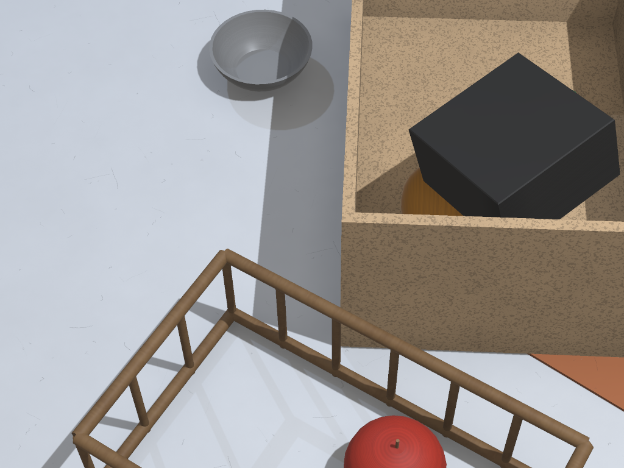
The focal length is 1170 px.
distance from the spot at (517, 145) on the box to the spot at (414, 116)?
229 millimetres.

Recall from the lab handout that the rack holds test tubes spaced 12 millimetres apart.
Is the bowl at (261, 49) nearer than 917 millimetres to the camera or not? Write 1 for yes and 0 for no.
0

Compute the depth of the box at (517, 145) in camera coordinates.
859 millimetres.

